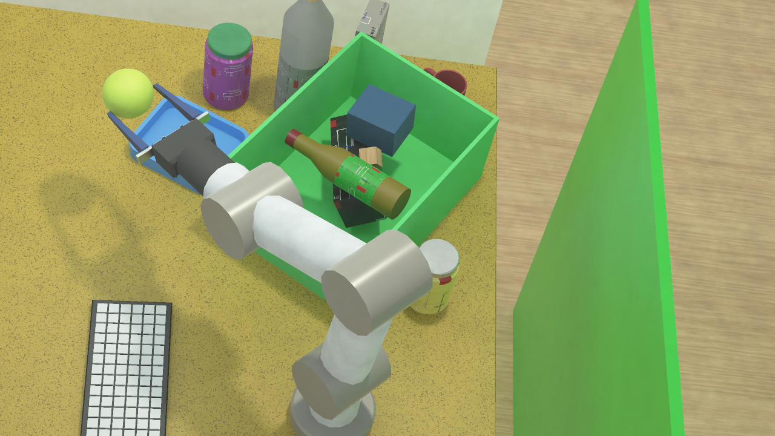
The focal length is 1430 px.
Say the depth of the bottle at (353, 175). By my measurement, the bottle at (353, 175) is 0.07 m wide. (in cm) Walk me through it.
True size = 7.0 cm (from the question)
Endpoints: (337, 185), (355, 156)
Size in pixels = sqrt((355 - 337)^2 + (185 - 156)^2) = 34 px
Depth = focal length * true size / size in pixels = 1430 * 7.0 / 34 = 294.4 cm
